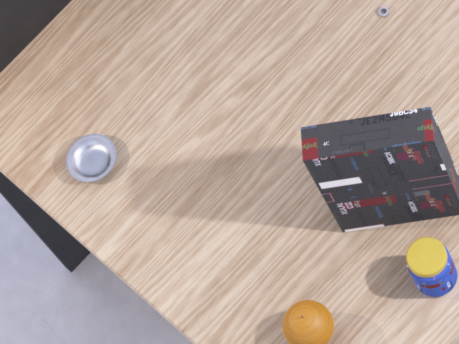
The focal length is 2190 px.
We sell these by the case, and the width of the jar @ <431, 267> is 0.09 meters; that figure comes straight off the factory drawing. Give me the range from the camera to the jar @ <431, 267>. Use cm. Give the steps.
Actual size ≈ 9.0 cm (from the question)
Opposite edges: (412, 276), (450, 257)
Apparent size = √((450 - 412)² + (276 - 257)²) = 42 px
Depth = focal length · actual size / apparent size = 2190 · 9.0 / 42 = 469.3 cm
